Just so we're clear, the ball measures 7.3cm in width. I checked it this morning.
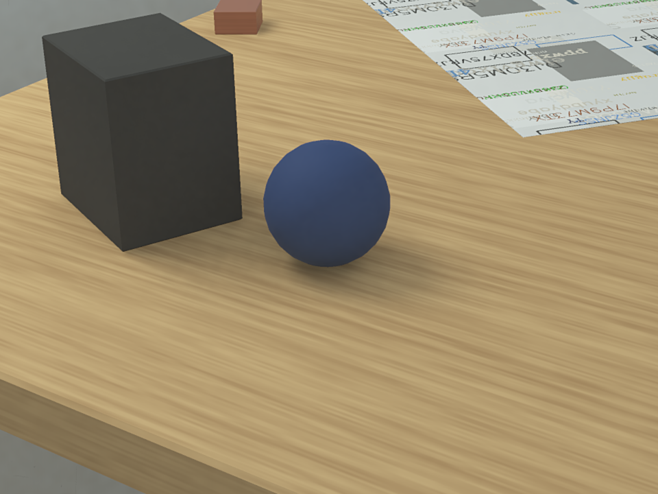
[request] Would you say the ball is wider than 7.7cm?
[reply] Nope.
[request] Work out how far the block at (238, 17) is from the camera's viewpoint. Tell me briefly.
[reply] 121cm from the camera.
